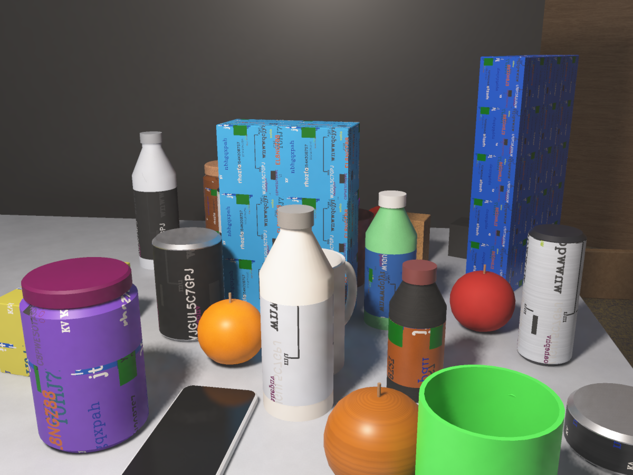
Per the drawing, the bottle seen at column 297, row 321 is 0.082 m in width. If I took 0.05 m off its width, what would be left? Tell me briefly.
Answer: It works out to 0.032 m.
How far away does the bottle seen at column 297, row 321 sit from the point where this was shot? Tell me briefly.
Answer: The depth of the bottle seen at column 297, row 321 is 0.687 m.
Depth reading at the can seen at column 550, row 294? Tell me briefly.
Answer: The camera sees the can seen at column 550, row 294 at a depth of 0.813 m.
